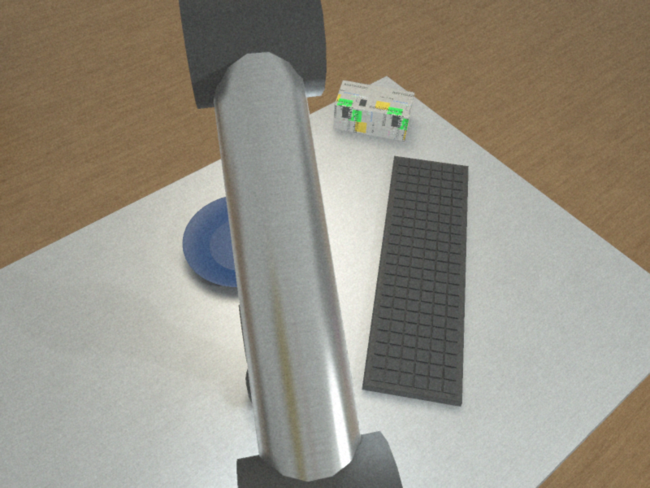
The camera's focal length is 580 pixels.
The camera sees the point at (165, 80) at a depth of 2.32 m.
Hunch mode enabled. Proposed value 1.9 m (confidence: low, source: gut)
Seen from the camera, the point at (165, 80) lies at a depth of 2.32 m.
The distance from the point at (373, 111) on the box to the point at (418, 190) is 0.17 m.
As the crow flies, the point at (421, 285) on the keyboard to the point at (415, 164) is 0.24 m.
